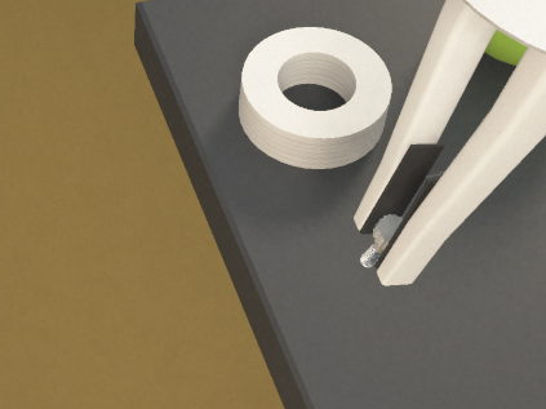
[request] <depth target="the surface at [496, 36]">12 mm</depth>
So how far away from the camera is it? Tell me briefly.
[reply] I think there's been a mix-up: it looks like 663 mm, not 12 mm.
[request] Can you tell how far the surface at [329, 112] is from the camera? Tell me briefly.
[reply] Roughly 643 mm.
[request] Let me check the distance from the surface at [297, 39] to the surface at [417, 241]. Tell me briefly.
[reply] approx 192 mm
